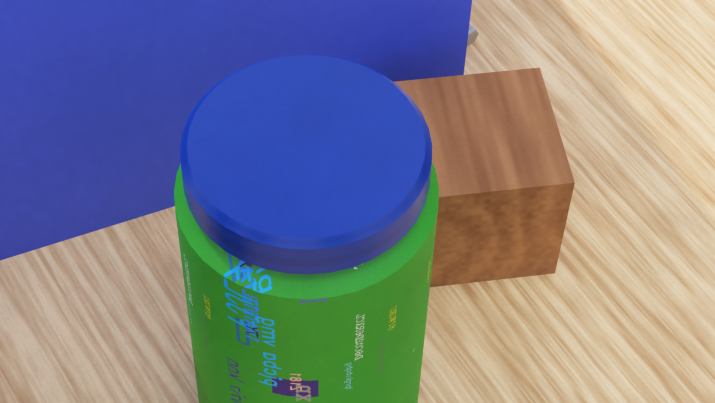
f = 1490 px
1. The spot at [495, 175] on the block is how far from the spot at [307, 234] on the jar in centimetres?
about 14.9 centimeters
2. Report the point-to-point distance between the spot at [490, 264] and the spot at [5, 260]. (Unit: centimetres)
about 17.9 centimeters
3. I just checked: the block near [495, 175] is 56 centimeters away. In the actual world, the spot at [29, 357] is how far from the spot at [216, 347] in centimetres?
about 13.7 centimeters
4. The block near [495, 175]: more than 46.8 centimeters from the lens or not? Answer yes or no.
yes
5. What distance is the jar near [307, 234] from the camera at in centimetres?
about 41.2 centimeters
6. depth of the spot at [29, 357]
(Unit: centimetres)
about 57.6 centimeters
